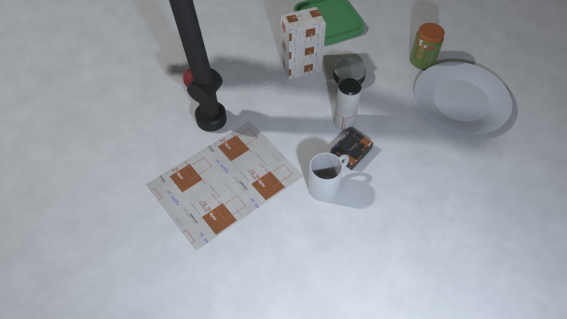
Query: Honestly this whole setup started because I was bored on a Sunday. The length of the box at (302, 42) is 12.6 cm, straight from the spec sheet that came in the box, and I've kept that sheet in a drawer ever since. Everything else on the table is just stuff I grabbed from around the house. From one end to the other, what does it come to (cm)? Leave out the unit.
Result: 12.6
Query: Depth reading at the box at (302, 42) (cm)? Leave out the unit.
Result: 88.4
